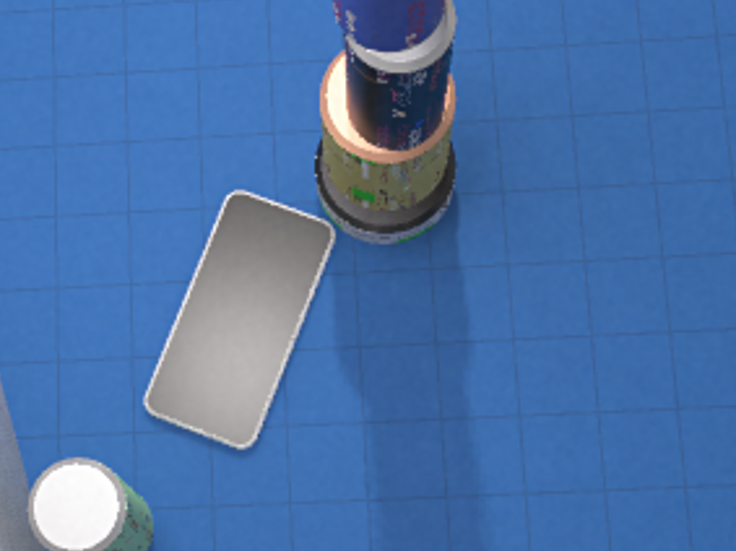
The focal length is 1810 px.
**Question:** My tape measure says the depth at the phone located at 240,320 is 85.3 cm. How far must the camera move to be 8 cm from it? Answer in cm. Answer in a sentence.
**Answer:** That would be 77.3 cm.

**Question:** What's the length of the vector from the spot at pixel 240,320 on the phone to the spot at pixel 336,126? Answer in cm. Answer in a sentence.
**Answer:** The spot at pixel 240,320 on the phone and the spot at pixel 336,126 are 13.2 cm apart.

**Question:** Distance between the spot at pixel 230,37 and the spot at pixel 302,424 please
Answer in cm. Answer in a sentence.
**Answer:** As the crow flies, the spot at pixel 230,37 to the spot at pixel 302,424 is 19.6 cm.

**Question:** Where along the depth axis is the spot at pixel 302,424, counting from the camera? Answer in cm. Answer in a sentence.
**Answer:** The spot at pixel 302,424 is at a depth of 84.9 cm.

